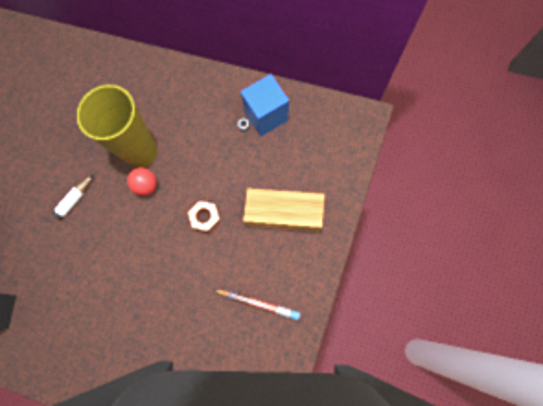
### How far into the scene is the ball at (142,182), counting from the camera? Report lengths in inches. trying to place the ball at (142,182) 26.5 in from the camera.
18.4 in

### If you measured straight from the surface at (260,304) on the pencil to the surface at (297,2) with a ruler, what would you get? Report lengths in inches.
24.8 in

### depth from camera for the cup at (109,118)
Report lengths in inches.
18.7 in

